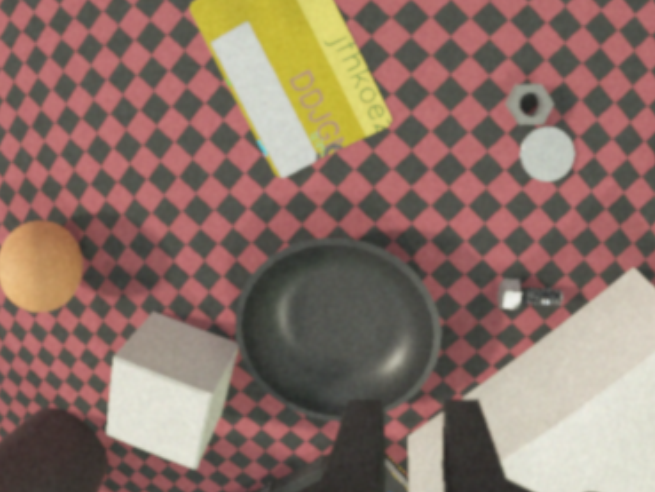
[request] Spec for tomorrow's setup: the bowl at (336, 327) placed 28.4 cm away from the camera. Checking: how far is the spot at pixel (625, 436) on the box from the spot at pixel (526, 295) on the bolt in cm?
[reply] about 7.5 centimeters
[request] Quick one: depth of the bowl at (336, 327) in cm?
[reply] about 24.5 centimeters
